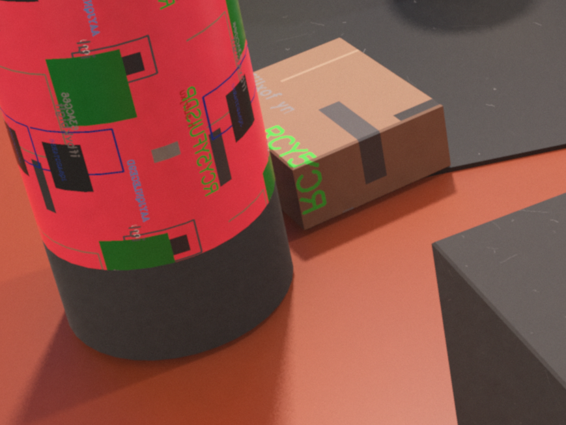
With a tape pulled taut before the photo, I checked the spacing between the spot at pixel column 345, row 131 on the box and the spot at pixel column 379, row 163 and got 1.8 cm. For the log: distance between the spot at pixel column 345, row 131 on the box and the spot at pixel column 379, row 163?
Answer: 1.8 cm.
